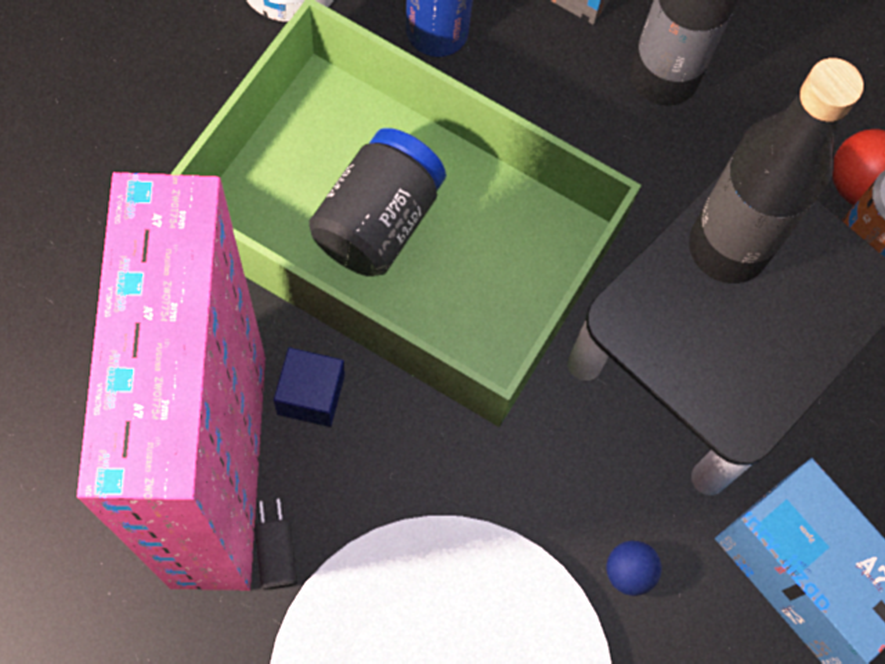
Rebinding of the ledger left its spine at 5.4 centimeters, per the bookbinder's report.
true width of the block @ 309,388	4.4 centimeters.
